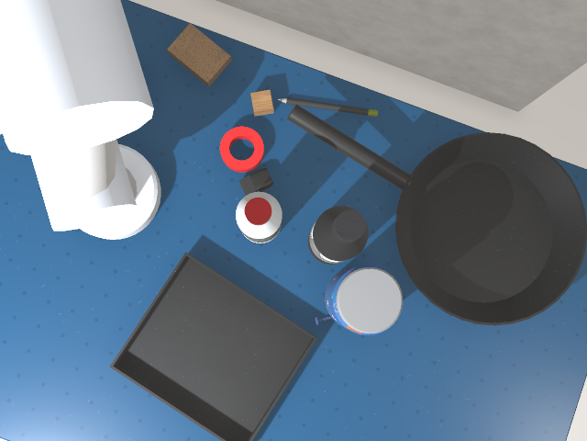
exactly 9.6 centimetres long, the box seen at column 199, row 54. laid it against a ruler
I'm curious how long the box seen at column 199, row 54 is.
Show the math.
True span = 9.6 cm (given)
Answer: 9.6 cm
